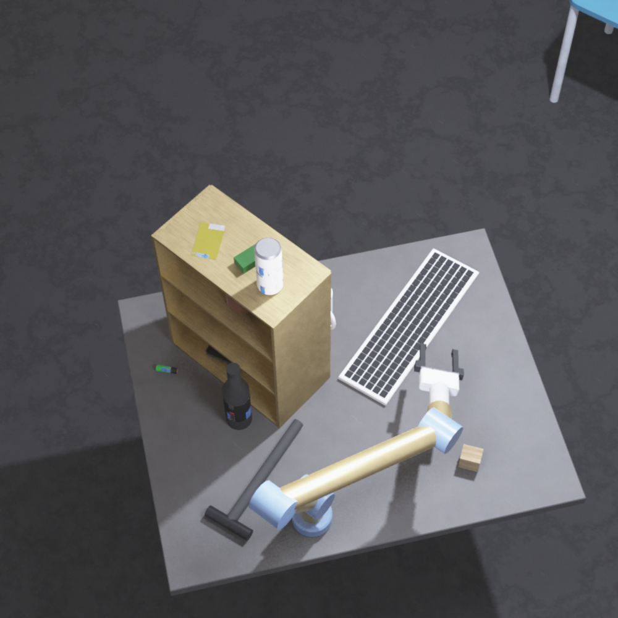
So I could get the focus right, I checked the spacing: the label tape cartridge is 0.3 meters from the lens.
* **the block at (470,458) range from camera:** 2.83 meters.
